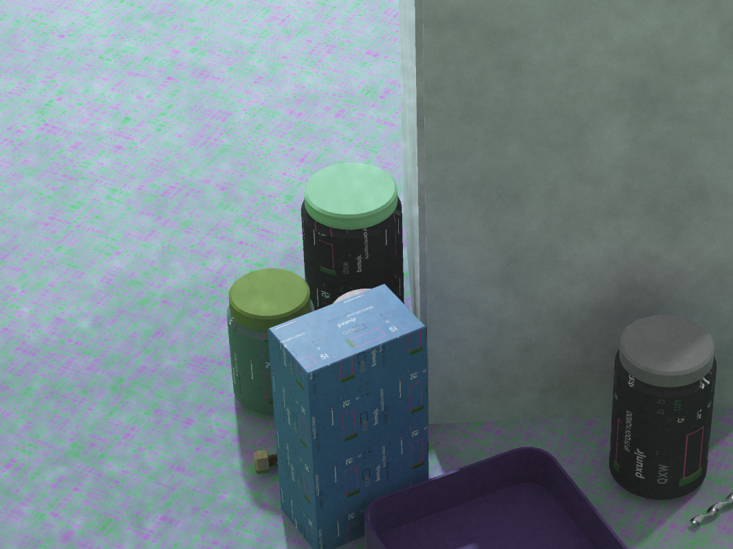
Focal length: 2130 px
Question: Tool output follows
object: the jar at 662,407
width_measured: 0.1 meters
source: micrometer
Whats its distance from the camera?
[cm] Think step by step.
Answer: Actual size = 10.0 cm (given)
Endpoints: (613, 404), (712, 410)
Size in the image = sqrt((712 - 613)^2 + (410 - 404)^2) = 99 px
Distance = focal length * actual size / size in the image = 2130 * 10.0 / 99 = 215.2 cm
